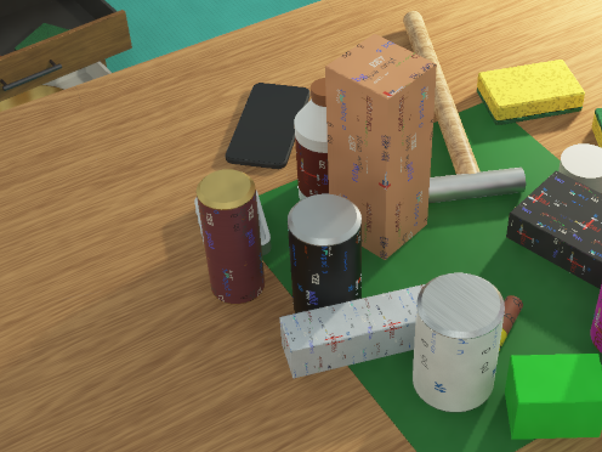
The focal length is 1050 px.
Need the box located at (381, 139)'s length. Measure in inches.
It measures roughly 8.5 inches.
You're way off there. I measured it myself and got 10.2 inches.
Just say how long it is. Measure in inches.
You said it's 10.2 inches.
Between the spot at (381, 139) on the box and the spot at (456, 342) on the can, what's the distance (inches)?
9.9 inches
